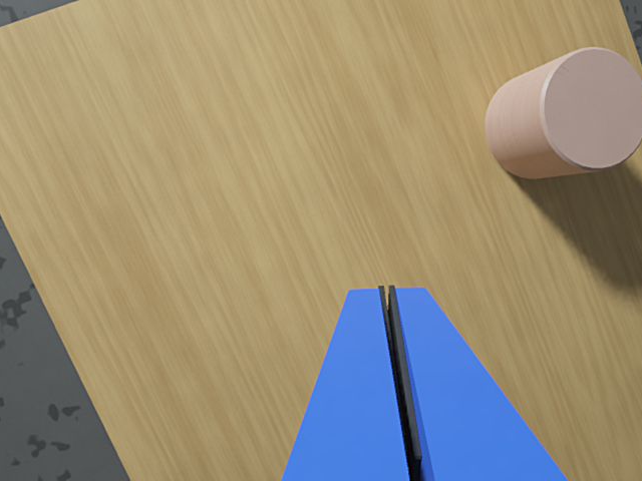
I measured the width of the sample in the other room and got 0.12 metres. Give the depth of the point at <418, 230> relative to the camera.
approximately 0.25 metres

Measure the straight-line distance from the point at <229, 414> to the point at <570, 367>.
approximately 0.152 metres

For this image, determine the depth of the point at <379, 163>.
approximately 0.245 metres

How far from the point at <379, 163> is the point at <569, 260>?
approximately 0.097 metres

